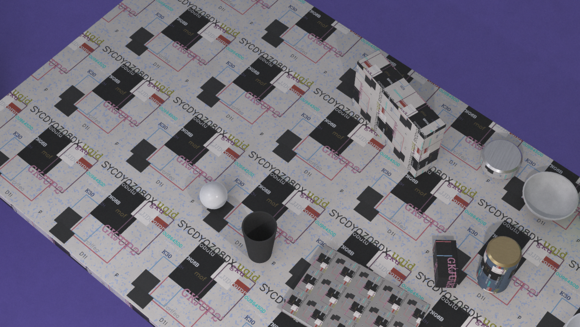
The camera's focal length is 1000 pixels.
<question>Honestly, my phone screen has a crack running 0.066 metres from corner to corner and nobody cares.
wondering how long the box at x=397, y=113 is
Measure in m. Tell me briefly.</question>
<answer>Probably 0.26 metres.</answer>
